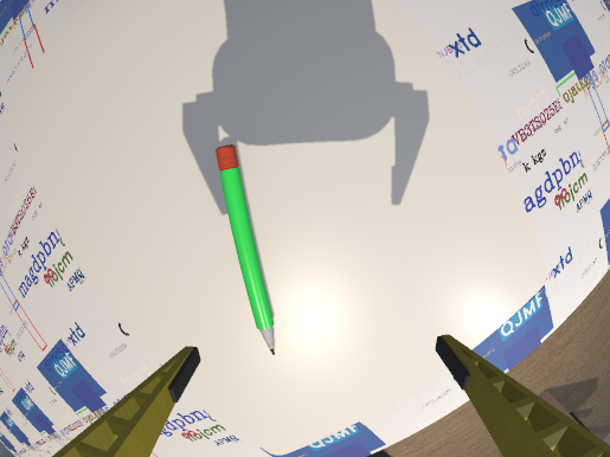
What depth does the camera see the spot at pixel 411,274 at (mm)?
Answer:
~169 mm
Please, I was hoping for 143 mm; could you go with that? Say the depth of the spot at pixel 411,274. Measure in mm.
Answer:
~169 mm
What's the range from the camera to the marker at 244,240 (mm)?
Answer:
~154 mm
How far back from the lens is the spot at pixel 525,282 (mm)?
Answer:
~171 mm
